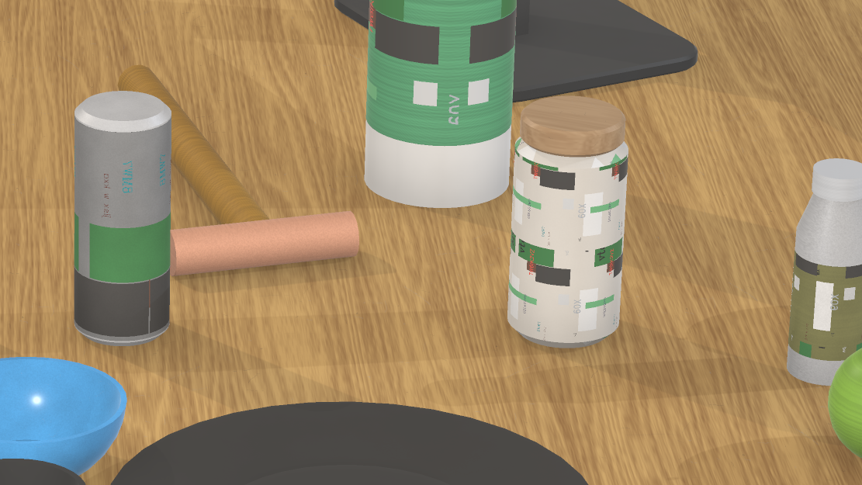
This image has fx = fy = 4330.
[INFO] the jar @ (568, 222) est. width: 0.06 m.
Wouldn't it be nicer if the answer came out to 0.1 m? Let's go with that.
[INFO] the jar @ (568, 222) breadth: 0.06 m.
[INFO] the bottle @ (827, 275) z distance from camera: 2.35 m.
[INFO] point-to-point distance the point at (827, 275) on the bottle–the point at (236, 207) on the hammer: 0.37 m.
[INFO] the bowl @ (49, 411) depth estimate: 2.28 m.
